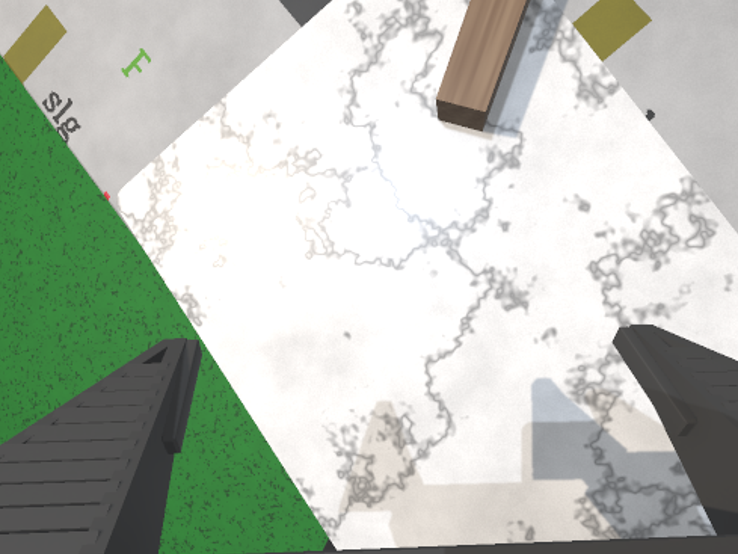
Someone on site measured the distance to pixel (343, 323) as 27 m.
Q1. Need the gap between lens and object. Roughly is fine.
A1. I think there's been a mix-up: it looks like 27 cm, not 27 m.

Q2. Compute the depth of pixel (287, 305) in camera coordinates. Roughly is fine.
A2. Approximately 28 cm.

